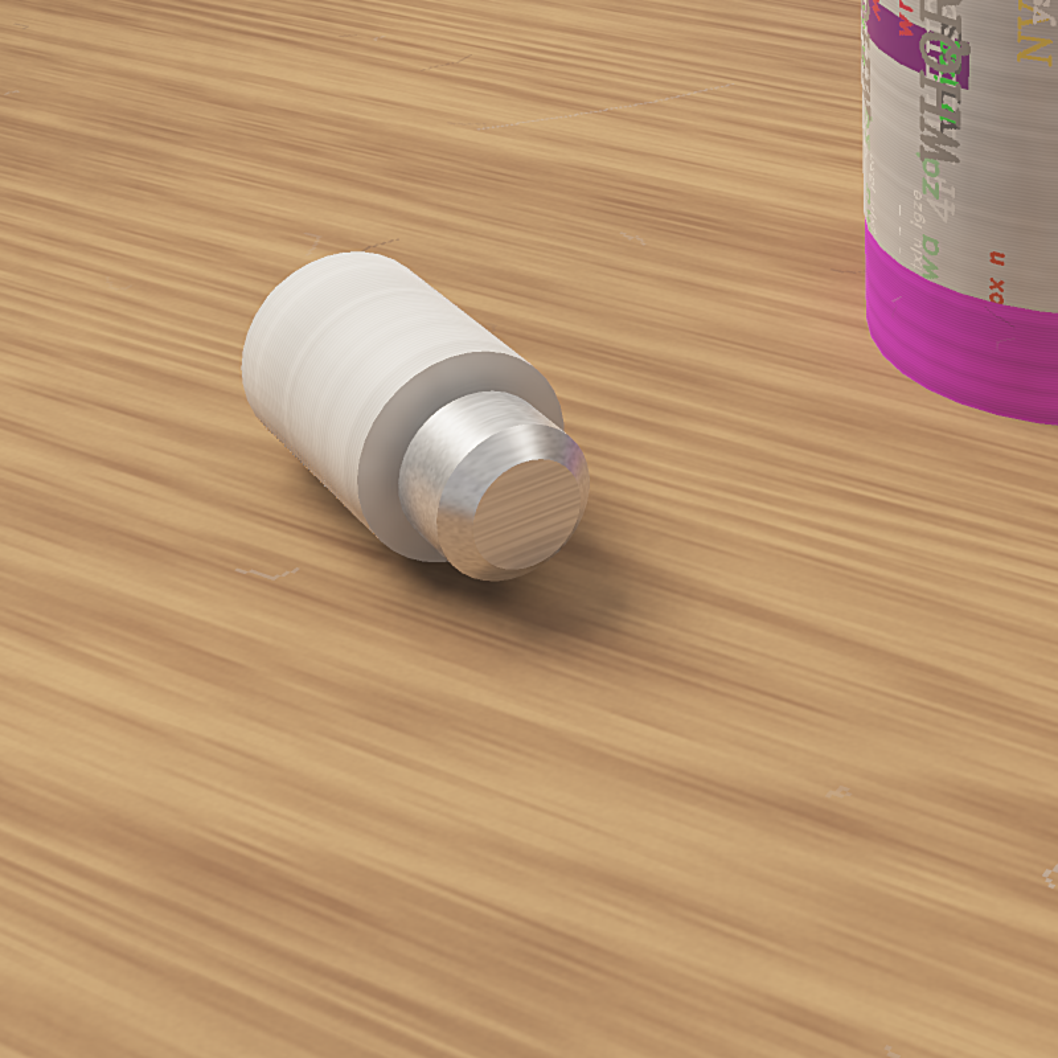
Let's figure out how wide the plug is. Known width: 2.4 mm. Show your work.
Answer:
2.4 mm can't be right, so I'll go by the picture.
Distance ~ 23.9 cm
Edge pixels: (338, 499), (496, 337)
Apparent span = sqrt((496 - 338)**2 + (499 - 337)**2) = 226 px
Focal length ~ 2250 px
True span = distance * apparent span / focal length = 23.9 * 226 / 2250 = 2.4 cm
